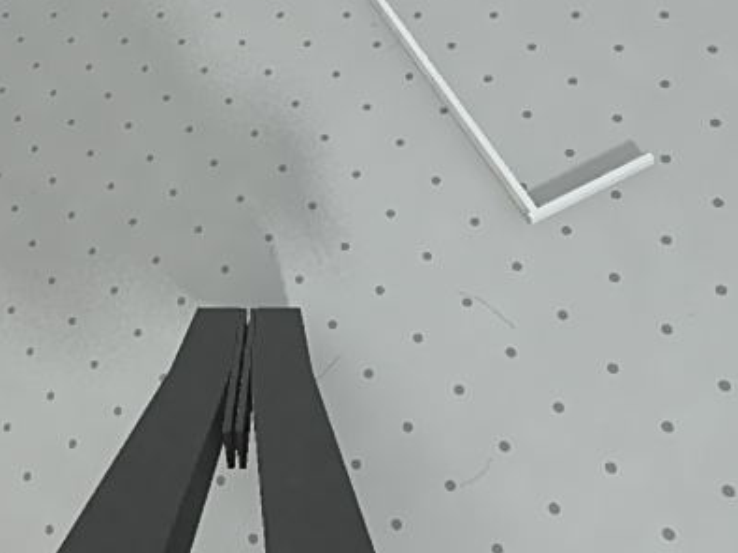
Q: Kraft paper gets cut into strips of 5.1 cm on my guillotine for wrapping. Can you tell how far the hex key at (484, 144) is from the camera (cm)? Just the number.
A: 12
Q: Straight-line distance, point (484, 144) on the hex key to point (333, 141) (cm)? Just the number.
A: 3.7
